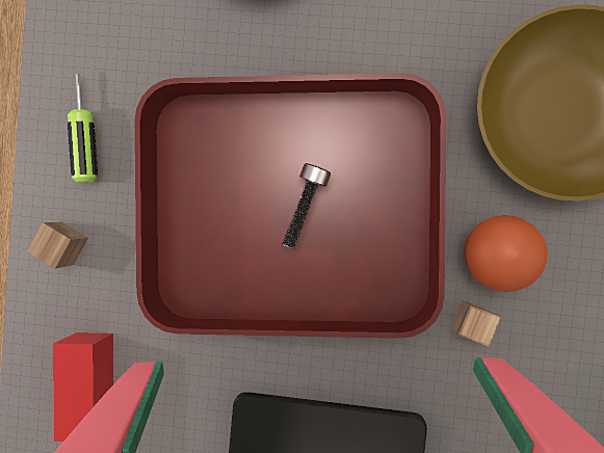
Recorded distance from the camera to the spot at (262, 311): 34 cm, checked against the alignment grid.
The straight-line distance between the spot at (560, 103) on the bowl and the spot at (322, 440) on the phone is 28.6 cm.
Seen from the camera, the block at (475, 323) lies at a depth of 31.3 cm.
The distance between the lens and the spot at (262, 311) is 34 cm.
